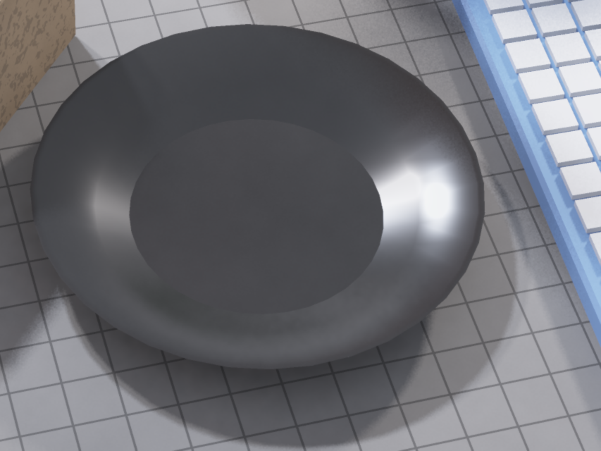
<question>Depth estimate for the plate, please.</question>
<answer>100.2 cm</answer>
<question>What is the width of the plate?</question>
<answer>19.1 cm</answer>
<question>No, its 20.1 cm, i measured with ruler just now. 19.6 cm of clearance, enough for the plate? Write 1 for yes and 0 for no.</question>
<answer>0</answer>
